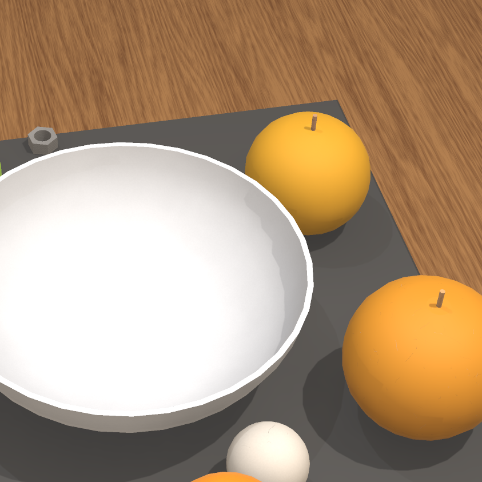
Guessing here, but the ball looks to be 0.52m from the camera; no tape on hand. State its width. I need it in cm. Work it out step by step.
Depth ≈ 63.9 cm
Edge pixels: (235, 437), (307, 475)
Apparent span = √((307 − 235)² + (475 − 437)²) = 81 px
Focal length ≈ 1350 px
Physical span = depth × apparent span ÷ focal length = 63.9 × 81 ÷ 1350 = 3.8 cm
